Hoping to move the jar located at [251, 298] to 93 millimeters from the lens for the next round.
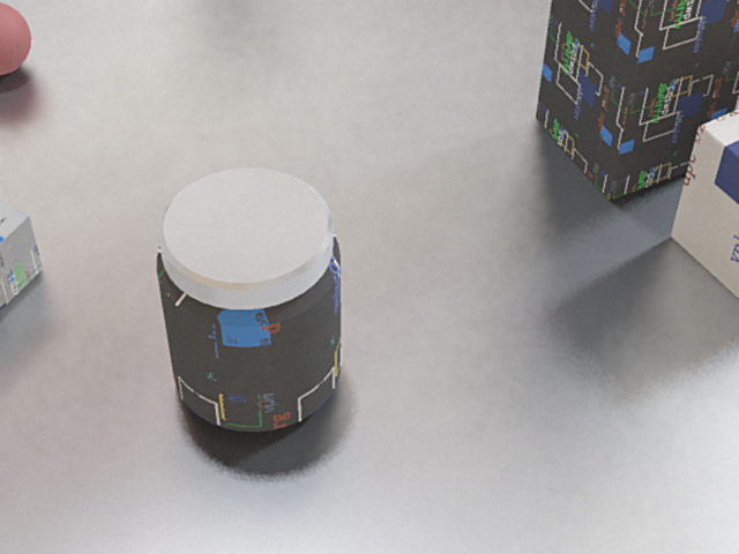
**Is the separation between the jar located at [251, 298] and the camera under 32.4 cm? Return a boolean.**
False

